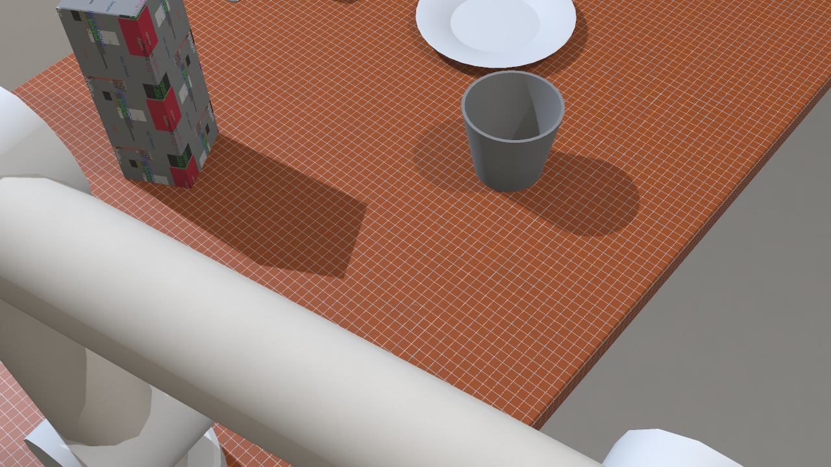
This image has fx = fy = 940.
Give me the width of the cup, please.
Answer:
around 8.4 centimeters
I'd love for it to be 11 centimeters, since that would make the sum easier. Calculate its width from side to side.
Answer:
around 8.4 centimeters
